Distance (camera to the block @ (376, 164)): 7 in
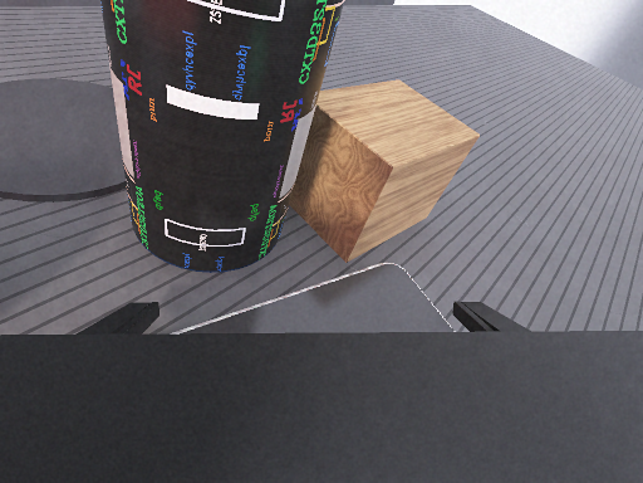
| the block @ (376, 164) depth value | 7 in |
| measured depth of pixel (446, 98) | 18 in |
